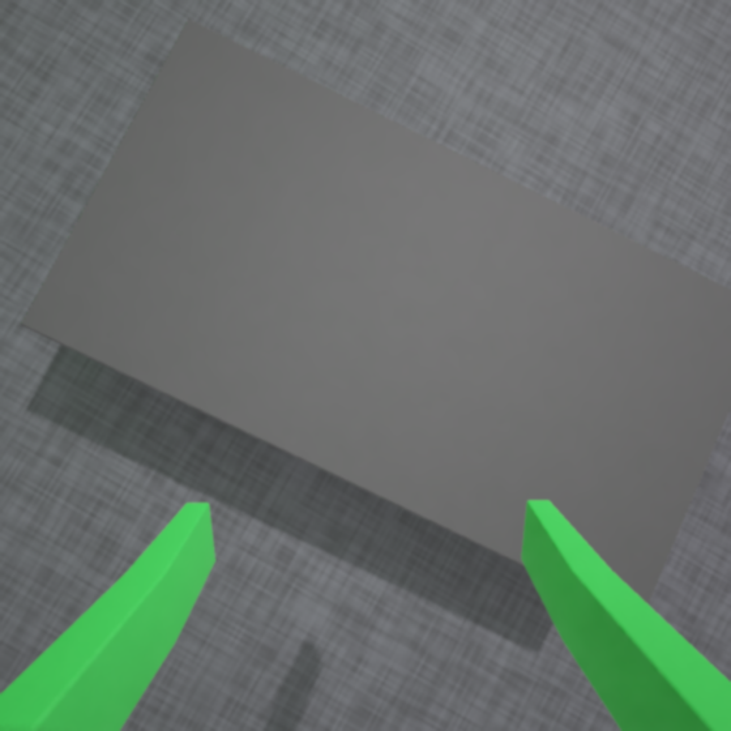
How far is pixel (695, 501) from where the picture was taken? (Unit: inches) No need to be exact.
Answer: Its depth is about 8 inches.
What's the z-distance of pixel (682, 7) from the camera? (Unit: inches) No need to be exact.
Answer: I'd say 8 inches.
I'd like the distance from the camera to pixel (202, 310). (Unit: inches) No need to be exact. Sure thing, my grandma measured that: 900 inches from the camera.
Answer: It looks closer to 6 inches, so I'd double-check that 900 inches.
